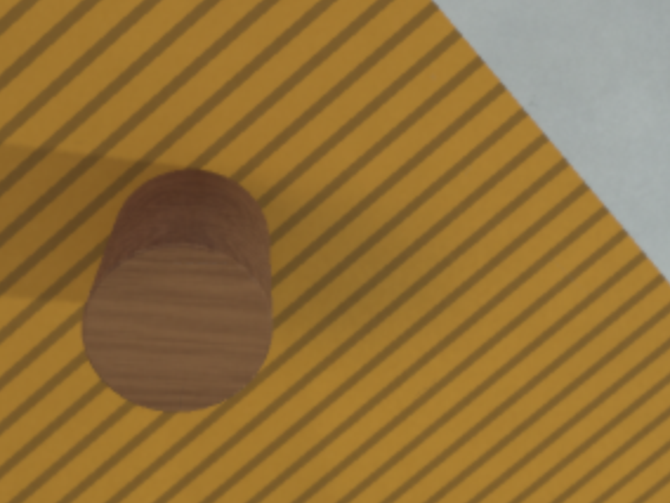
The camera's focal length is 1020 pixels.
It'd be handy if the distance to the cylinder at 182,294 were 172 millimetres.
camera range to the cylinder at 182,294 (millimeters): 208
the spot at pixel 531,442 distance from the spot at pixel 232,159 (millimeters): 116
